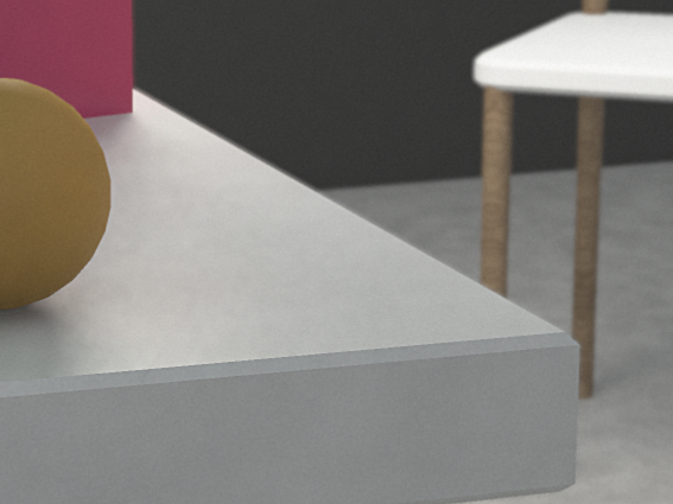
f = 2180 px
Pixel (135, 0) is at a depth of 358.7 cm.
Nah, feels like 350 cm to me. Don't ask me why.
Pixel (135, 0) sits 358.7 cm from the camera.
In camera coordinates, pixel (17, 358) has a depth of 36.9 cm.
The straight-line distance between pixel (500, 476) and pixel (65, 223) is 8.9 cm.
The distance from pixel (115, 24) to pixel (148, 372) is 25.5 cm.
